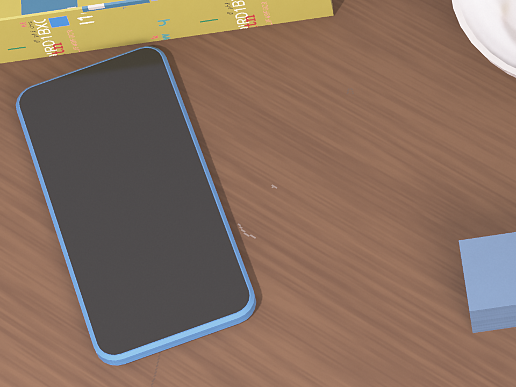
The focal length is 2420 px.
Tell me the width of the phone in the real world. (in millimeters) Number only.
75
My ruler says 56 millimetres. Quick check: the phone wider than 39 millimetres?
yes
